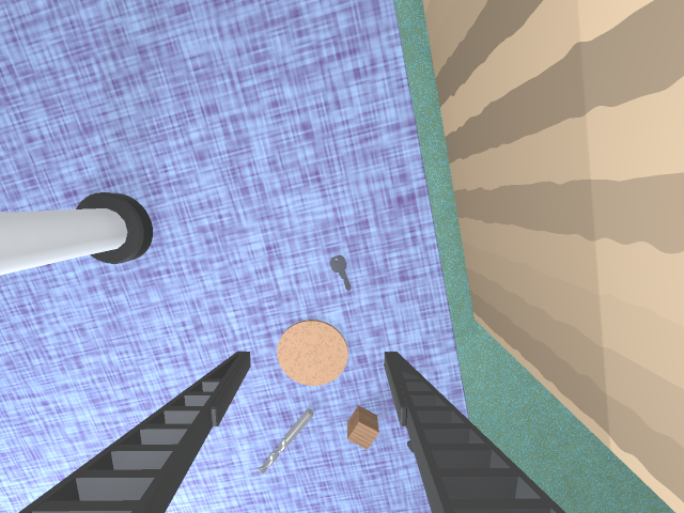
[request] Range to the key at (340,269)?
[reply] 37.3 centimetres.
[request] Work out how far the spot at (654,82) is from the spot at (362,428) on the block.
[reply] 58.6 centimetres.
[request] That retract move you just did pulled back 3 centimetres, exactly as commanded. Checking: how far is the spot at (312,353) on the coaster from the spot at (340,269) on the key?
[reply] 12.6 centimetres.
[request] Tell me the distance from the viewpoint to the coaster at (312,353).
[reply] 39.7 centimetres.
